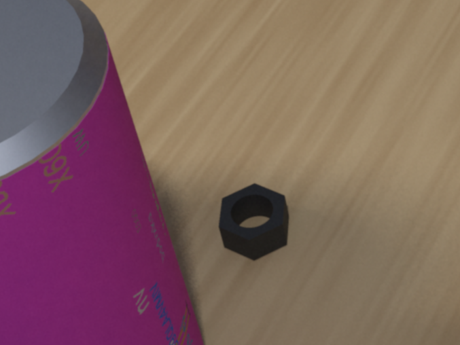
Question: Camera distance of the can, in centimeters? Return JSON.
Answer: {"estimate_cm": 25.2}

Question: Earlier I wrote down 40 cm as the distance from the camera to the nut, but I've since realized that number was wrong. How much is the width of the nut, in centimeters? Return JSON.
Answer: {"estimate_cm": 2.1}

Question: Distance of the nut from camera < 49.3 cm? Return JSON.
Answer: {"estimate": true}

